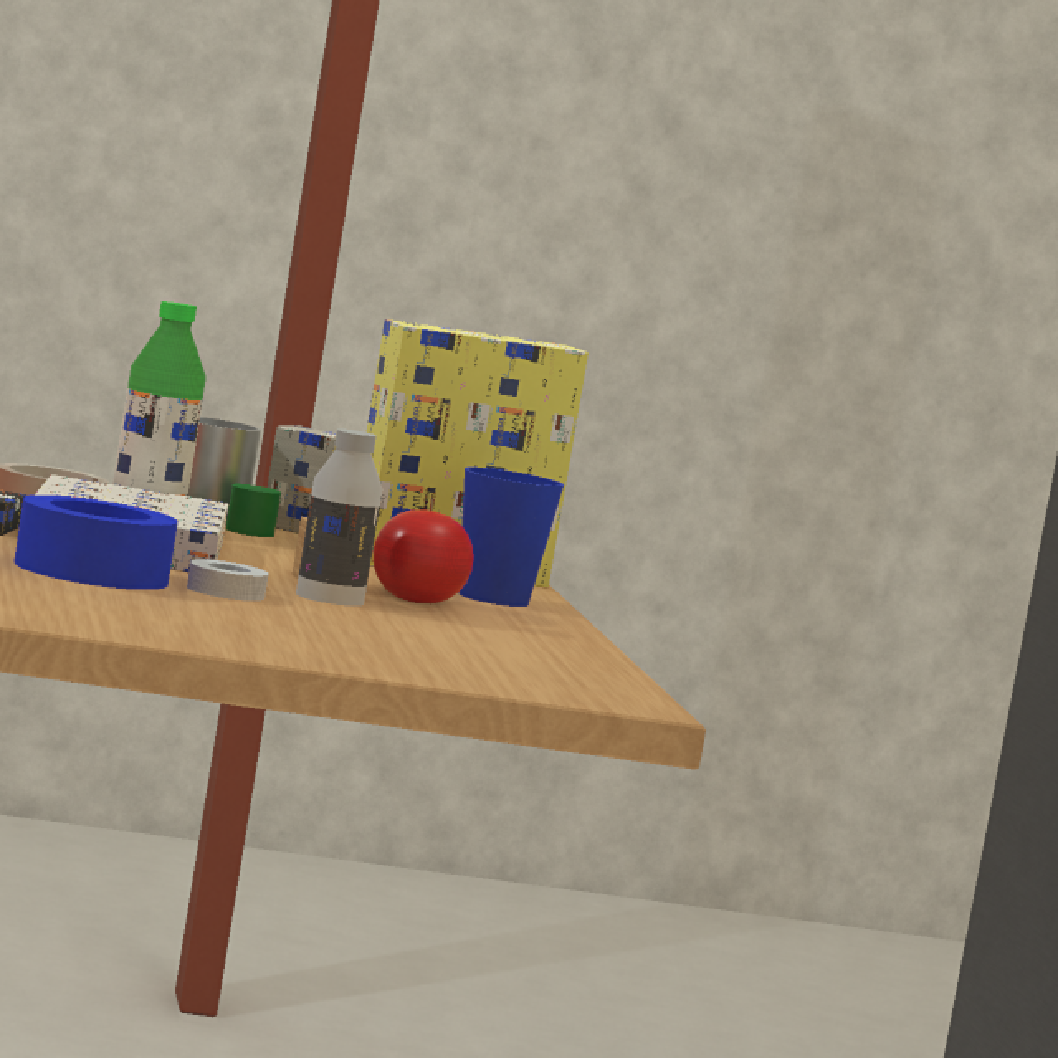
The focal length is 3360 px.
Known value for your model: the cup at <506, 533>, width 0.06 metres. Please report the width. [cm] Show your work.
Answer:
Physical span = 6.0 cm (as stated)
No estimate is needed, so the answer is 6.0 cm.
